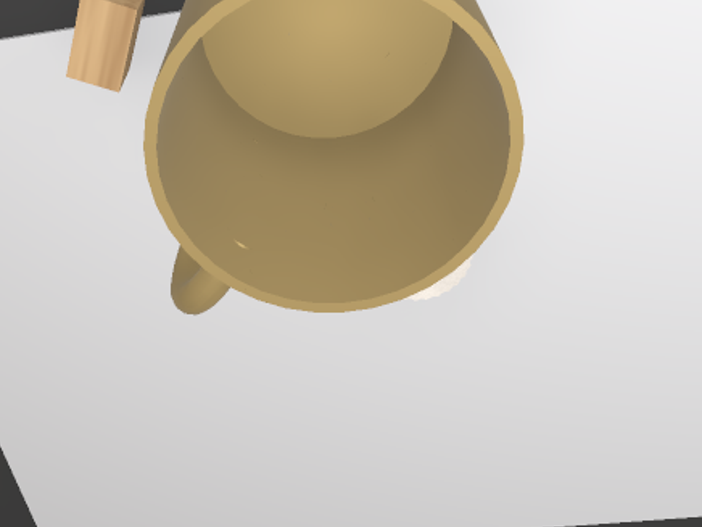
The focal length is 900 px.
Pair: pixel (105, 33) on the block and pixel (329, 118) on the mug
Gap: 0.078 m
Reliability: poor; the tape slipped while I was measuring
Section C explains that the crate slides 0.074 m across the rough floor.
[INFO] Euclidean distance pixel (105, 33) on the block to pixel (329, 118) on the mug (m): 0.08
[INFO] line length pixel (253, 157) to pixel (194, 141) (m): 0.036
